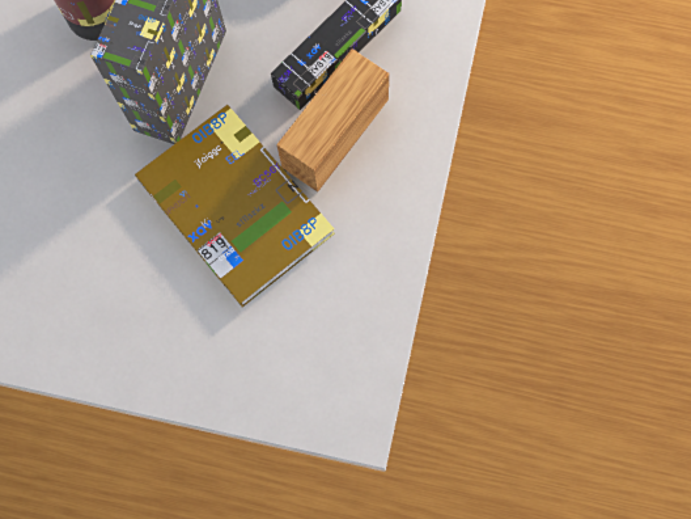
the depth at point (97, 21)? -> 1.32 m.
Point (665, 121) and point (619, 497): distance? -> 0.76 m.
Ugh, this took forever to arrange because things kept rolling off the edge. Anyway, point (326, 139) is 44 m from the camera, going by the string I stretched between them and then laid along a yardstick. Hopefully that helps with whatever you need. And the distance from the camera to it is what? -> 44 m can't be right. It looks like about 1.24 m.
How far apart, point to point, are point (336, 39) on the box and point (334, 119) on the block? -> 0.12 m.
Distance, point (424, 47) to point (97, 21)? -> 0.4 m.
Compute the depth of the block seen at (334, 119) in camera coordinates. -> 1.25 m.
